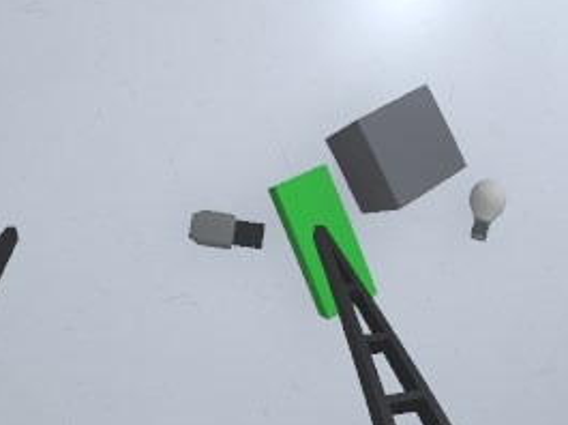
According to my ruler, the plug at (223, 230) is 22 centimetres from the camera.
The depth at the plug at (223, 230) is 22 centimetres.
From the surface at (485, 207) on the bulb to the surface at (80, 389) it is 23.3 centimetres.
